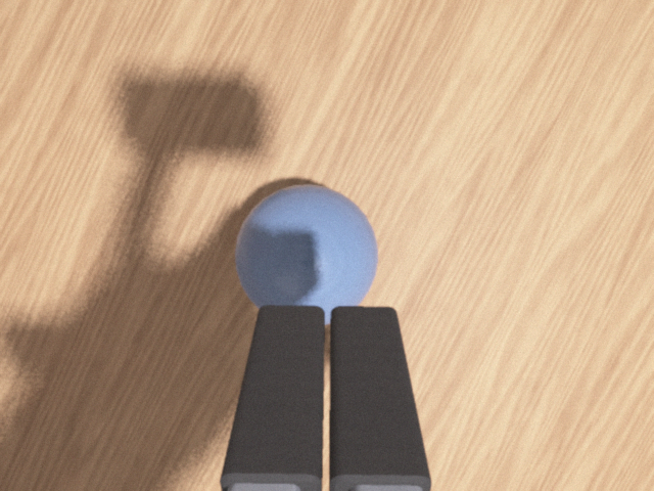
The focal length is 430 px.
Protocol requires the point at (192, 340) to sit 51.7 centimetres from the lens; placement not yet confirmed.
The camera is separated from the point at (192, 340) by 18.4 centimetres.
